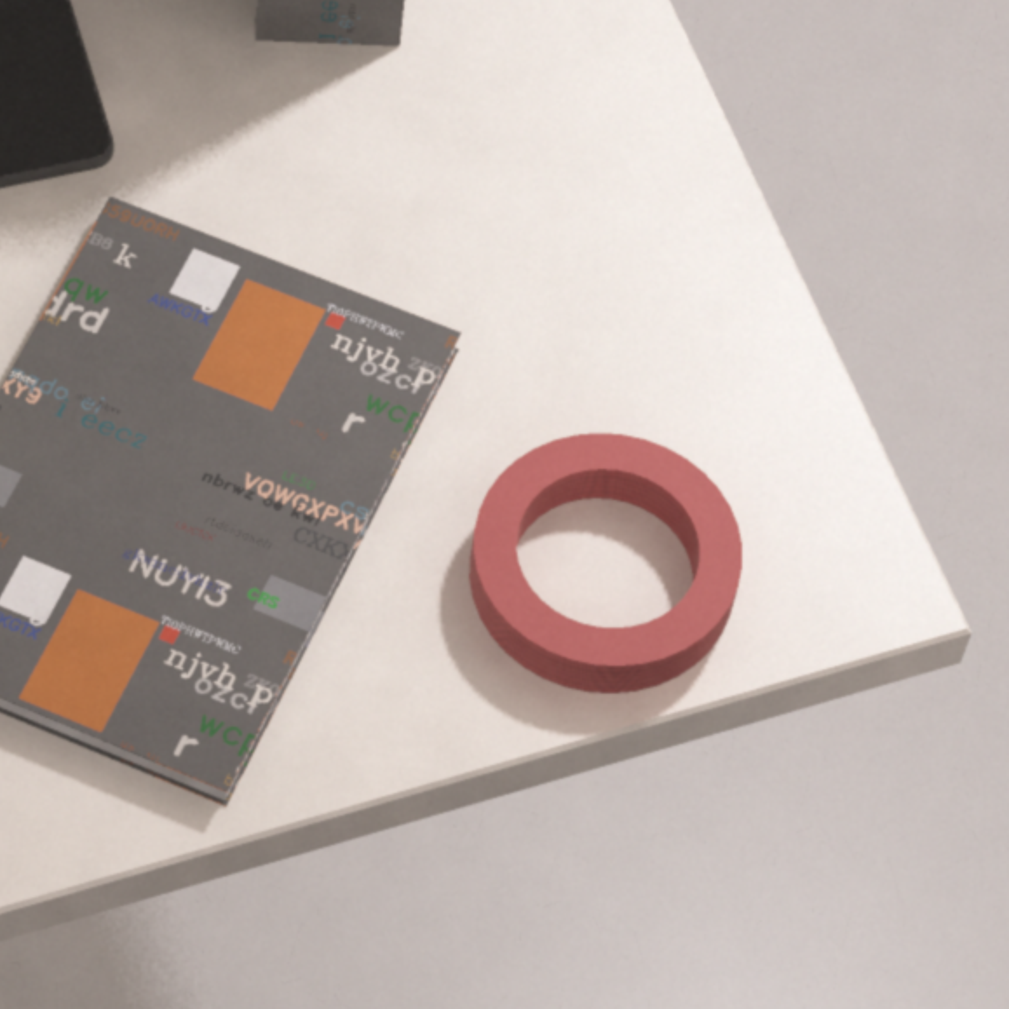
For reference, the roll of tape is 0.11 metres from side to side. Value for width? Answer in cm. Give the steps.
Actual size ~ 11.0 cm, as given
There's nothing to calculate: the width is 11.0 cm.
